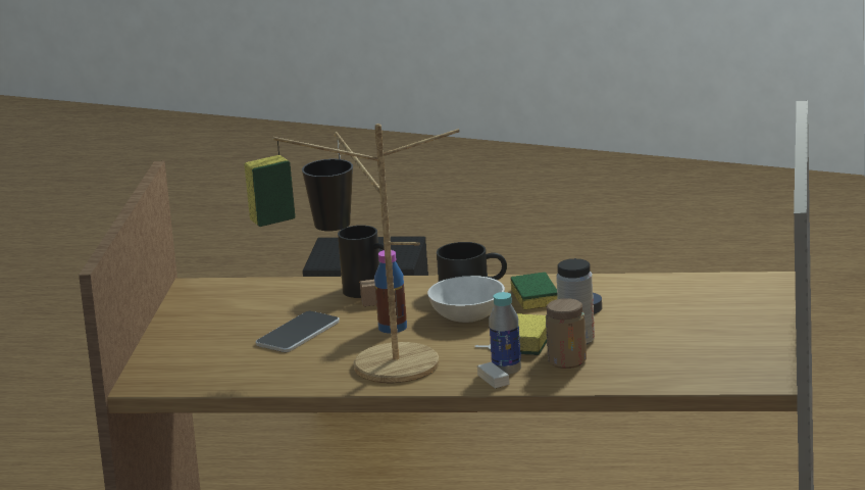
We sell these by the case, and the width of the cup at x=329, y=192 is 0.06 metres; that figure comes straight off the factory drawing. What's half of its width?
0.03 metres

